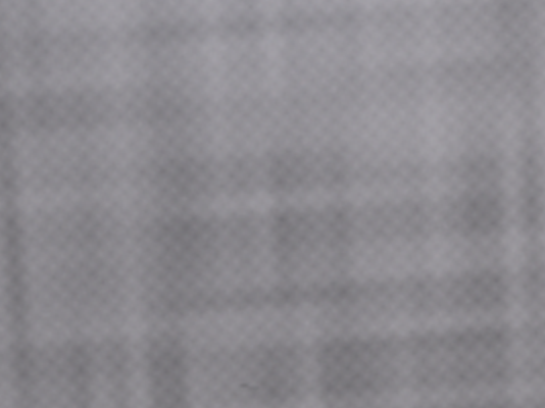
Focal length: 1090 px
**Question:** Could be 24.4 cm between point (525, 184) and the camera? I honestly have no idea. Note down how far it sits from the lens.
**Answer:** ~17.7 cm

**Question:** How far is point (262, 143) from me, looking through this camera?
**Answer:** ~16.8 cm

